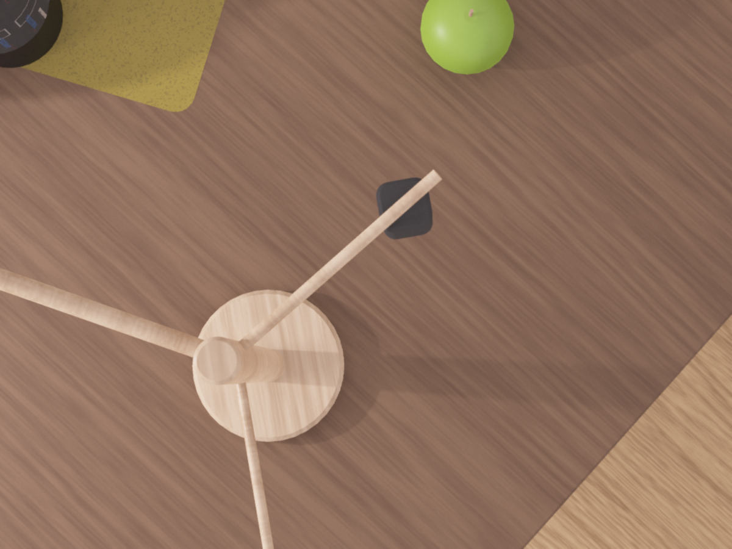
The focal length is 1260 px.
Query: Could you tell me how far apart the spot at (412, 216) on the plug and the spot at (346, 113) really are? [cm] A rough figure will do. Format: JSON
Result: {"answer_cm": 31}
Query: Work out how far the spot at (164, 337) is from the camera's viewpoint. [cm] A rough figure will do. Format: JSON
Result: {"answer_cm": 67}
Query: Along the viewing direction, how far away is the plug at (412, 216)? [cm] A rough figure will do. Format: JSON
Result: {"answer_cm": 61}
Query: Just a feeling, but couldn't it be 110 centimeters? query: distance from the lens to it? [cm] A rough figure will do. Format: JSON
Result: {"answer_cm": 61}
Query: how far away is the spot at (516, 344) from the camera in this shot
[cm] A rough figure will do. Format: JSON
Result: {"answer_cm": 89}
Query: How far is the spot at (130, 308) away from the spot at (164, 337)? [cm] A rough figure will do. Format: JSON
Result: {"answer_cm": 23}
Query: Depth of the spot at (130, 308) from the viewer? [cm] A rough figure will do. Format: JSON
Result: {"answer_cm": 90}
